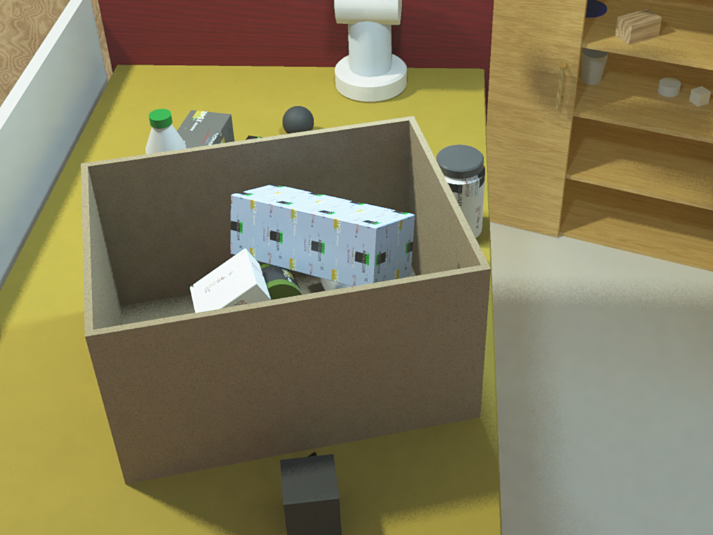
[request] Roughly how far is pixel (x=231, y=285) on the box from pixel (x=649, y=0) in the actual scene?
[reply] 70.3 inches
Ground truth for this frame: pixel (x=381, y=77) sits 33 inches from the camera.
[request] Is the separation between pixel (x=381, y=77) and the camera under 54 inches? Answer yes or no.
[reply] yes
